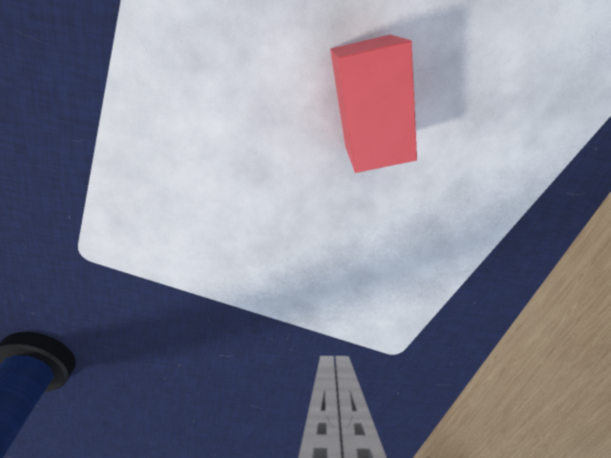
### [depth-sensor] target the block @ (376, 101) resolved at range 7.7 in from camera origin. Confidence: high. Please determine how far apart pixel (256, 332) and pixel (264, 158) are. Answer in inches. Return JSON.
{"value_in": 7.1}

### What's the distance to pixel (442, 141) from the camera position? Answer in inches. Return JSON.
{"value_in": 10.2}

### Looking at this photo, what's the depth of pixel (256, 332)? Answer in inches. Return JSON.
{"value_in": 14}

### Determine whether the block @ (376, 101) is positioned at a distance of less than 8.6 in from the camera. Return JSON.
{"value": true}

